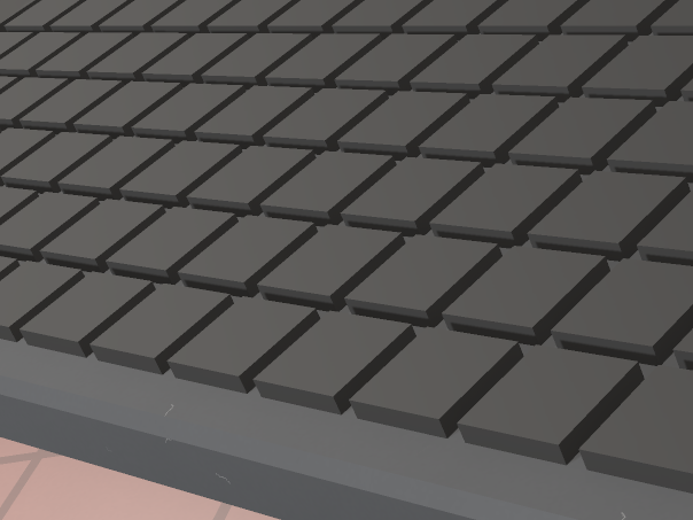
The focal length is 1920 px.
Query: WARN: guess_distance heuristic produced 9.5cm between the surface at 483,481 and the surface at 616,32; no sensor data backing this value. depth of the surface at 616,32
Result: 31.2cm
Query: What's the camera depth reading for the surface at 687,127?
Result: 27.1cm
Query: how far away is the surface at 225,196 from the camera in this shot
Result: 31.2cm
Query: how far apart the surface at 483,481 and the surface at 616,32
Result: 11.3cm
